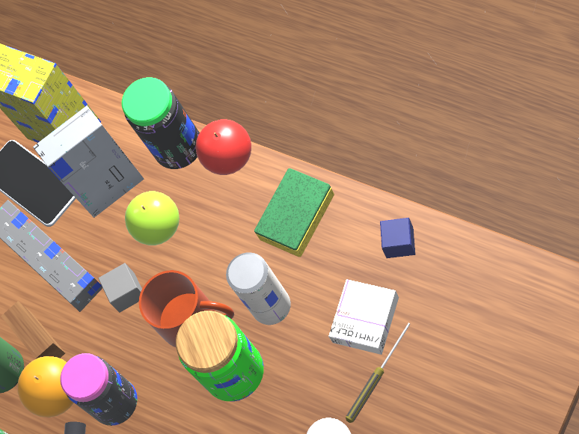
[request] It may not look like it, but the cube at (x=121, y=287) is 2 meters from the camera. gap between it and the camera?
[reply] 2 meters.
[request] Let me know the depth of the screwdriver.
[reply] 1.9 meters.
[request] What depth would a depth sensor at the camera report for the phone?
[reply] 2.13 meters.
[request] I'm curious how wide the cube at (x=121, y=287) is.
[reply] 0.05 meters.
